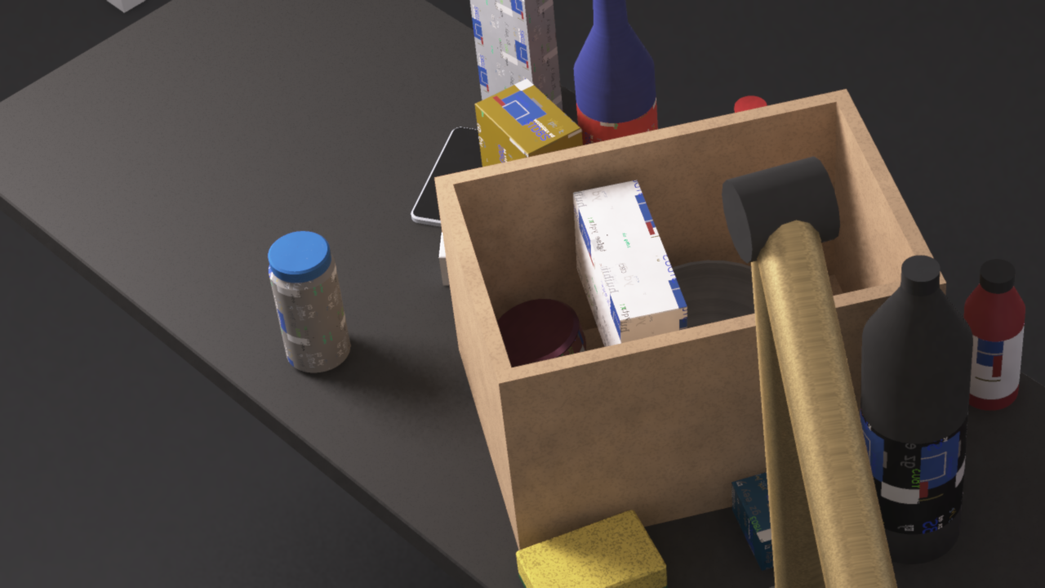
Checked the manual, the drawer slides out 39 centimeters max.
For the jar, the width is 6 centimeters.
